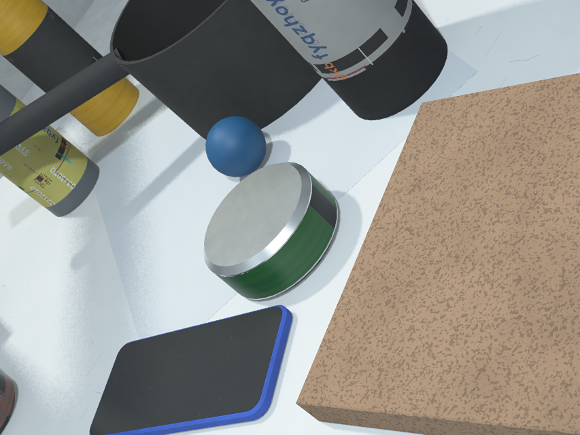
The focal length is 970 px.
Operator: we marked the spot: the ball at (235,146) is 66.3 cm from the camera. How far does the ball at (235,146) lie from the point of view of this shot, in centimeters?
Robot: 66.3 cm.
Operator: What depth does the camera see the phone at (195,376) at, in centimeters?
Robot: 57.7 cm.
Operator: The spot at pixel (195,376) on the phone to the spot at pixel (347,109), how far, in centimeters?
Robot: 21.1 cm.
